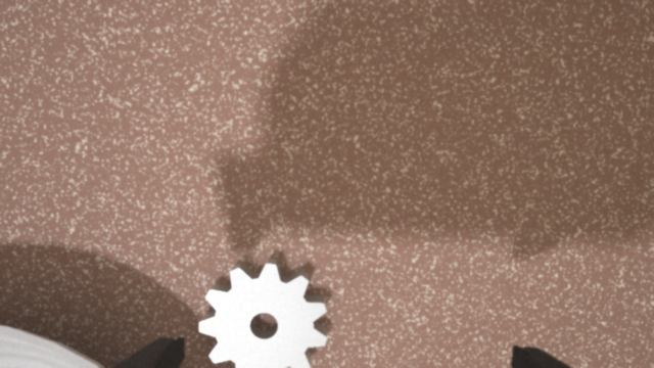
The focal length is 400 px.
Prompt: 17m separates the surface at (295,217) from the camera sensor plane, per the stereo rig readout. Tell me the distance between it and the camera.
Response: That 17m doesn't fit this picture. I'd estimate 0.162m.

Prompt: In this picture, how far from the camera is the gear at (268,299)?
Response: ~0.159m

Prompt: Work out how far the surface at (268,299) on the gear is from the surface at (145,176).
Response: ~0.068m

